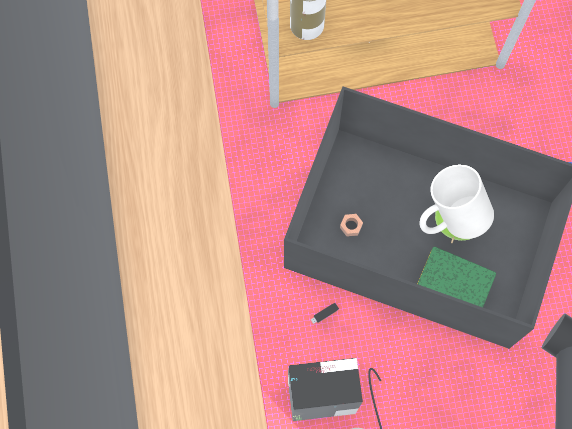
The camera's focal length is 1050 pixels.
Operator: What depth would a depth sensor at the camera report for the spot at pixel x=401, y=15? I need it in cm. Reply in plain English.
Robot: Maybe 163 centimetres.
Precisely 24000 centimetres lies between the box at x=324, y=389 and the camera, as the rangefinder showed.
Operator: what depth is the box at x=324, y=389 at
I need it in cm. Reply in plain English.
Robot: About 148 centimetres, going by the photo. Is 24000 centimetres a typo?
